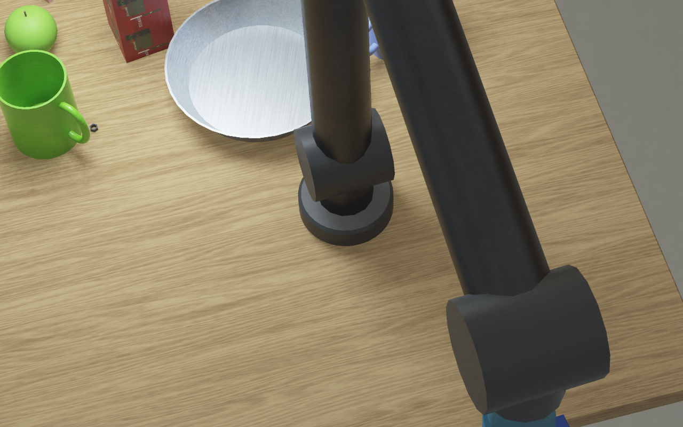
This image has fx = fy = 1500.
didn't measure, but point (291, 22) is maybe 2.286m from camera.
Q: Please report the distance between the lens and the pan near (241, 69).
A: The pan near (241, 69) sits about 2.001m away.
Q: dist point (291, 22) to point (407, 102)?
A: roughly 0.875m
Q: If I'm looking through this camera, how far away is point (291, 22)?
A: It's roughly 2.028m from the lens.
